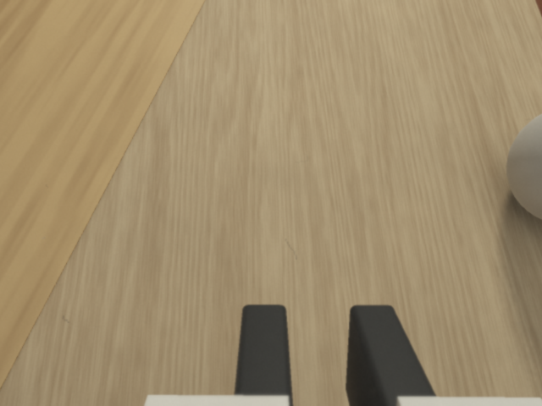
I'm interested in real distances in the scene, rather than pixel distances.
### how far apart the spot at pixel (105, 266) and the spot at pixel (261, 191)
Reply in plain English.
I get 7.4 centimeters.

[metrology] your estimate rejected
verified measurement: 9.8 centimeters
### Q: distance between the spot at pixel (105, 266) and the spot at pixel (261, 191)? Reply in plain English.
9.8 centimeters, going by the figure you gave.

